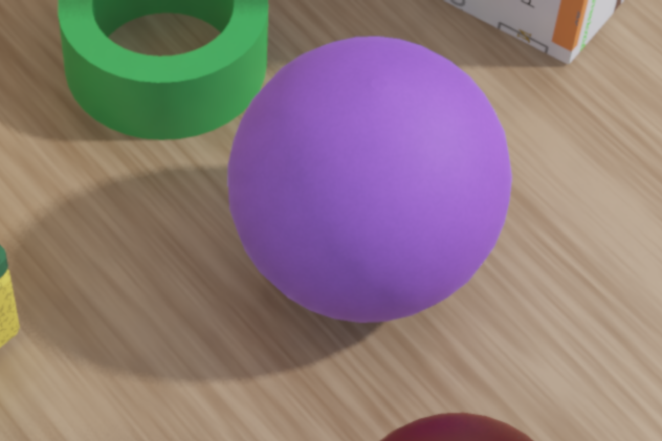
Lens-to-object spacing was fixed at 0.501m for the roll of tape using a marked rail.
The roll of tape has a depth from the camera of 0.501m.
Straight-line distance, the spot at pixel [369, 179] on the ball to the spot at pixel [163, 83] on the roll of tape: 0.1m.
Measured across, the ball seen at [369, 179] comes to 0.074m.
